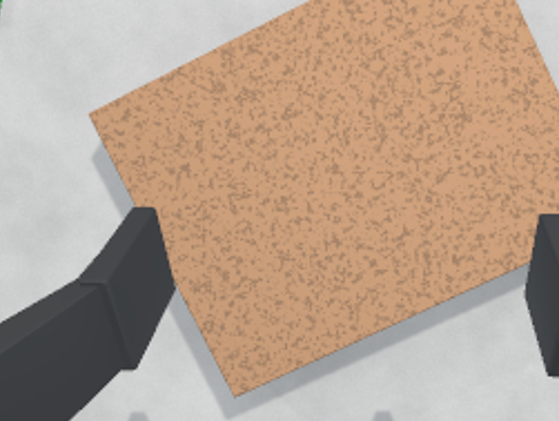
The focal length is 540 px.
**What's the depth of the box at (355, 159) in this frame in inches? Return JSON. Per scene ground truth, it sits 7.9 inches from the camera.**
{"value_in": 7.9}

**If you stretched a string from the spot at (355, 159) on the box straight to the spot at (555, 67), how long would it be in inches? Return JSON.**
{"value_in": 3.5}

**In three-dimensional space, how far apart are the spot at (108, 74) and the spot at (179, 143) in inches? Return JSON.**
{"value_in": 2}

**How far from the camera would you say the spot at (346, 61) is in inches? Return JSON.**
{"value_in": 7.7}

